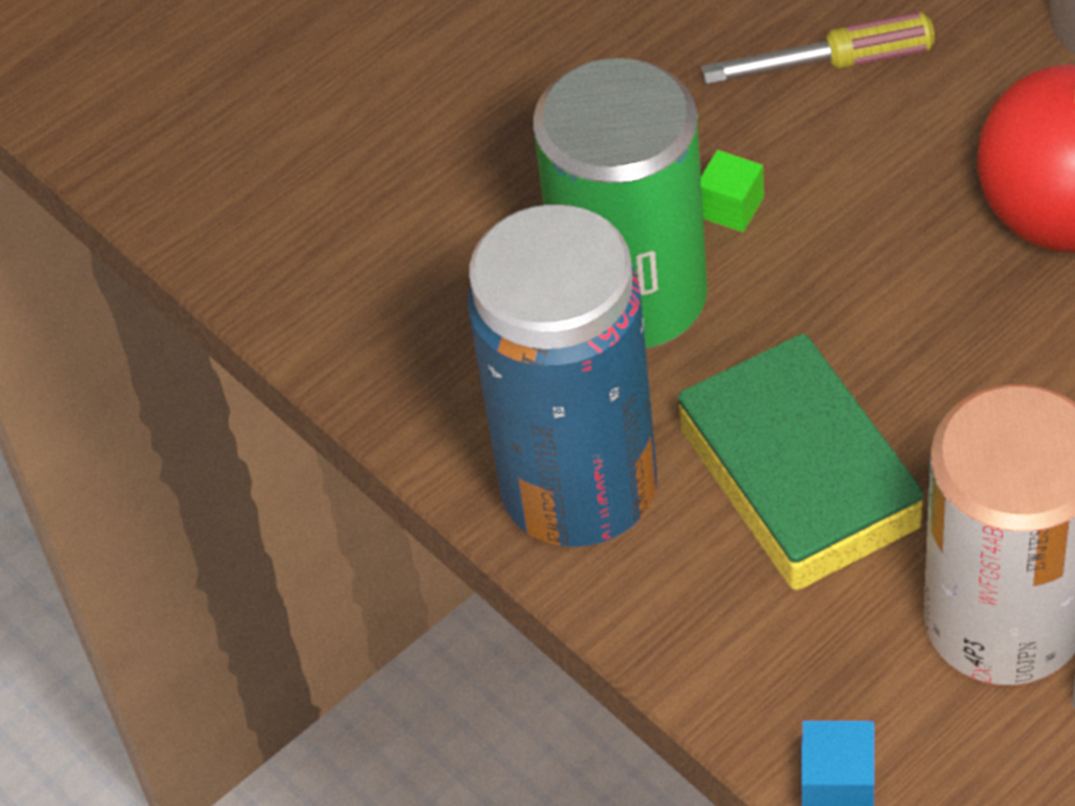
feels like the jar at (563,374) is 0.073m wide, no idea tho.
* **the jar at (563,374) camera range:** 1.085m.
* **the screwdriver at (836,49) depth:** 1.333m.
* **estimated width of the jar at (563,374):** 0.063m.
